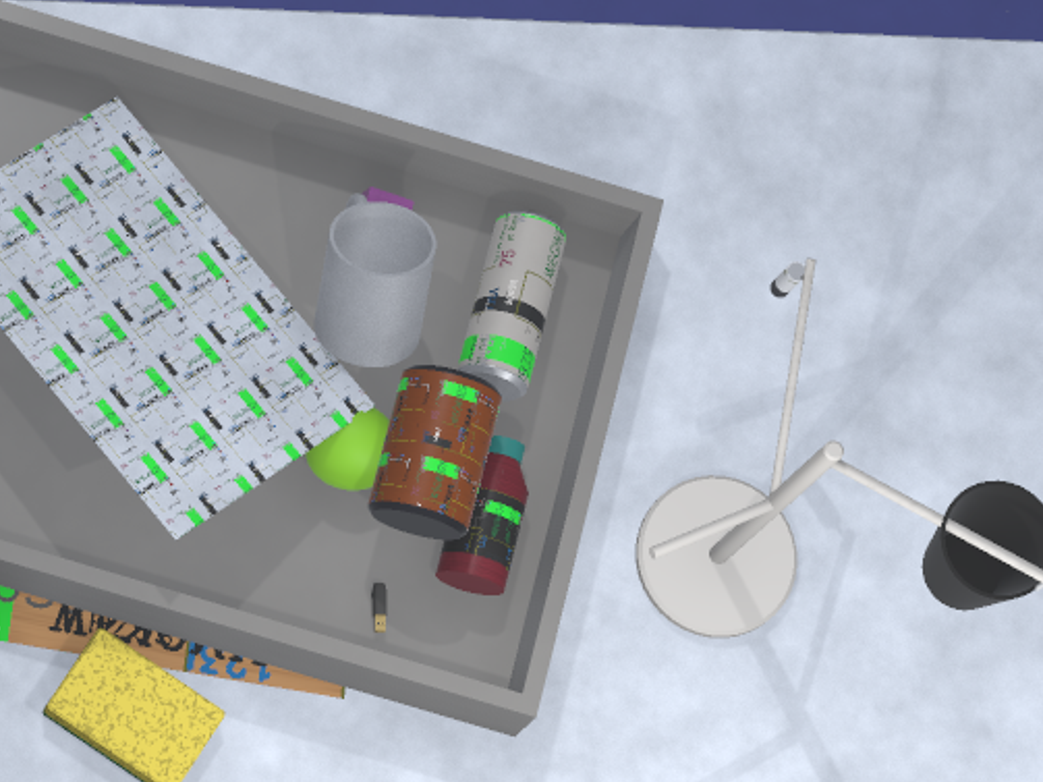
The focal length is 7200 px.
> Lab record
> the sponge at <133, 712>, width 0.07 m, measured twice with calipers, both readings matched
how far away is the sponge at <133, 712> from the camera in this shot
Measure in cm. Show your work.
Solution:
True size: about 7.0 cm (as stated)
Endpoints: (104, 756), (162, 670)
Apparent size = sqrt((162 - 104)^2 + (756 - 670)^2) = 104 px
Depth = focal length * true size / apparent size = 7200 * 7.0 / 104 = 484.6 cm
